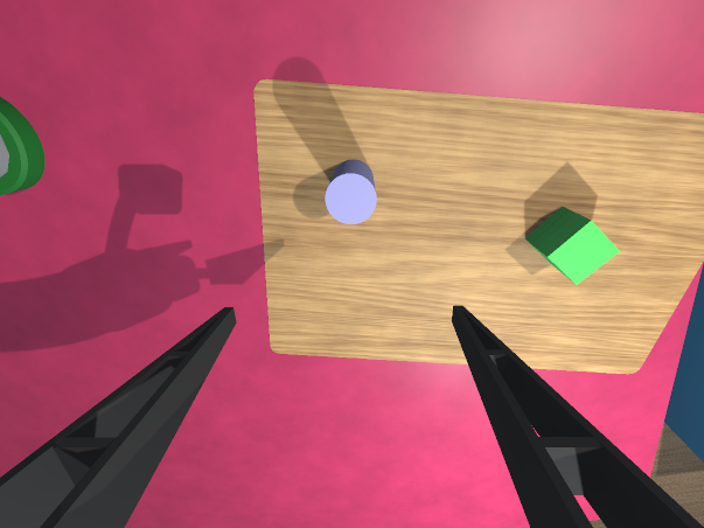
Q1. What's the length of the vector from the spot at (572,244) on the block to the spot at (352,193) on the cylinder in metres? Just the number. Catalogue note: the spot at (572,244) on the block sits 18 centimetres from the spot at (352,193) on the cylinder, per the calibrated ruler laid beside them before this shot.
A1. 0.18

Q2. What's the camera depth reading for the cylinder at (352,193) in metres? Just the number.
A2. 0.214

